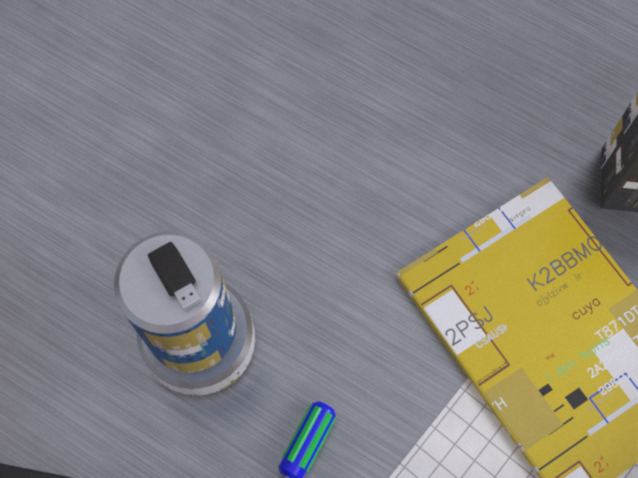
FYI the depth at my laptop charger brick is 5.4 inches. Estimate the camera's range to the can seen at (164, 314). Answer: Approx. 23.6 inches
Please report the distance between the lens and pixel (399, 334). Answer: Approx. 29.8 inches
